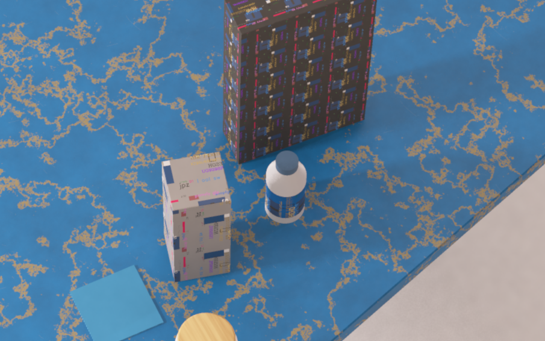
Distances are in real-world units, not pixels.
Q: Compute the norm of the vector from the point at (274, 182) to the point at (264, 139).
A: 0.11 m
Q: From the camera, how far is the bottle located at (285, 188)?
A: 3.24 m
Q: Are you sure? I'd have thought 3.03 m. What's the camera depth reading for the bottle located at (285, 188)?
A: 3.24 m
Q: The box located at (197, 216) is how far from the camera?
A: 3.13 m
